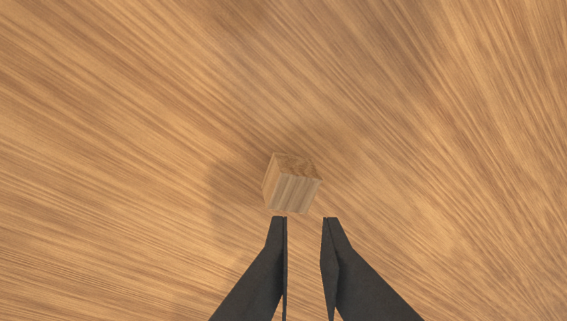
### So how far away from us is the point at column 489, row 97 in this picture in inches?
6.2 in

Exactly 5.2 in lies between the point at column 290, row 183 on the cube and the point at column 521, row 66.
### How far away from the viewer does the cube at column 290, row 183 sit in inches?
5.2 in

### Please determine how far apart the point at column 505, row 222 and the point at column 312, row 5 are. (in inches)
8.4 in

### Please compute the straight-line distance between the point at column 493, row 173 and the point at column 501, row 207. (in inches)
1.5 in

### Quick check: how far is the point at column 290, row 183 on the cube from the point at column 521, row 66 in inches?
5.2 in

